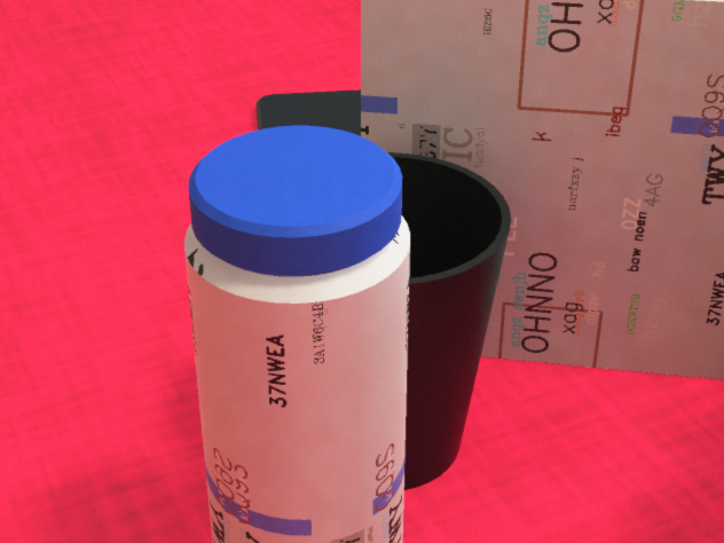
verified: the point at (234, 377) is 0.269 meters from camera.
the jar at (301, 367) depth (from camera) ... 0.262 meters
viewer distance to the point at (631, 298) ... 0.388 meters
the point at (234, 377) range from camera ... 0.269 meters
